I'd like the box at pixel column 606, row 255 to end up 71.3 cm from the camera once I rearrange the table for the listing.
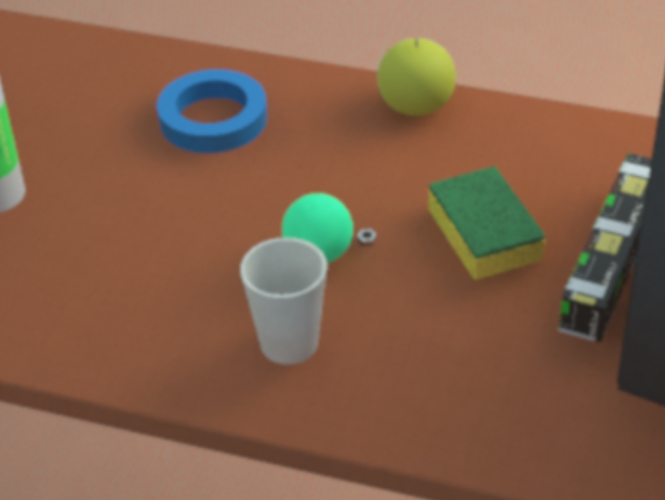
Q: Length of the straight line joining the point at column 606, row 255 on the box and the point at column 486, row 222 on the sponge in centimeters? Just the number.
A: 12.1
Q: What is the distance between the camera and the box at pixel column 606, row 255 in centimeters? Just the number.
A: 128.9
